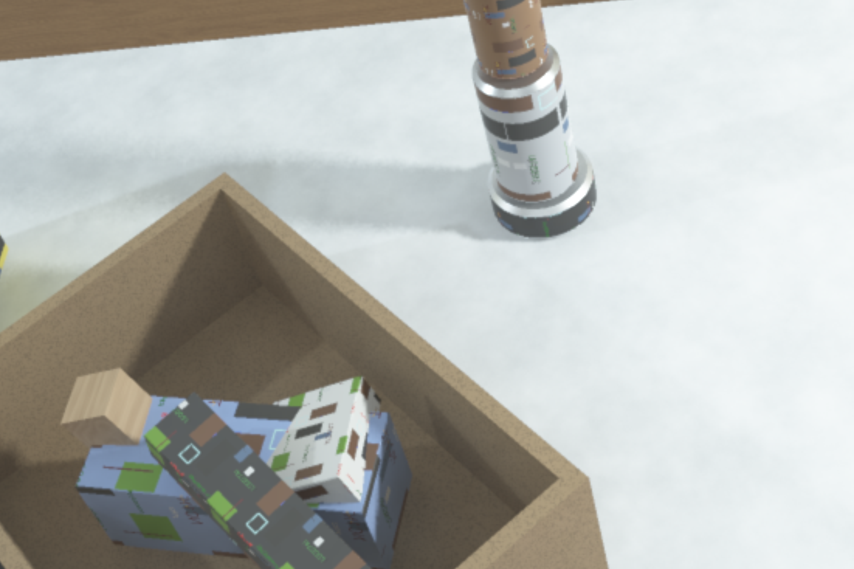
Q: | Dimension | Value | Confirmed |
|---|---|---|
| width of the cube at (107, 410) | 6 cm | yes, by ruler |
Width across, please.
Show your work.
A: True size ≈ 6.0 cm (as stated)
No estimate is needed, so the answer is 6.0 cm.
